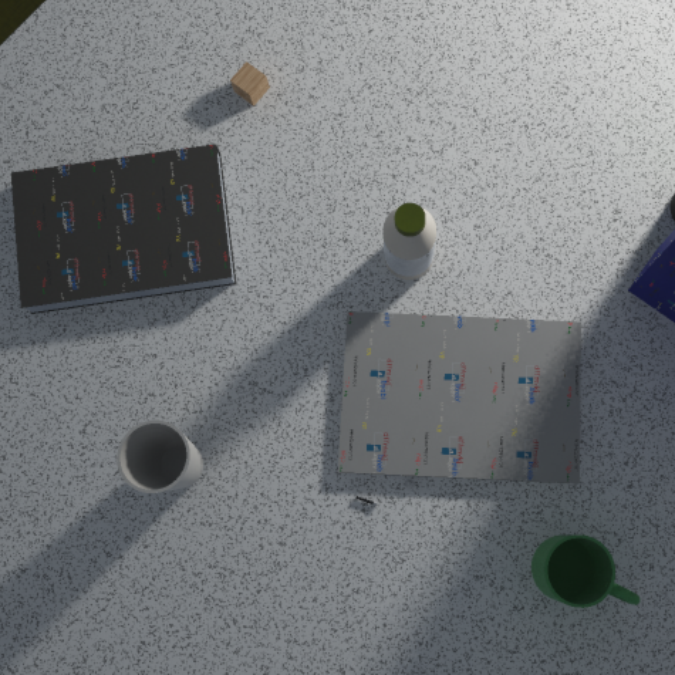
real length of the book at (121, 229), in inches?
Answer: That's around 8.8in.
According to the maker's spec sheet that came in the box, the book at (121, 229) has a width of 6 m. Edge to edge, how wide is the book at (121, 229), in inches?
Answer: That 6 m doesn't fit this picture. I'd estimate 6in.
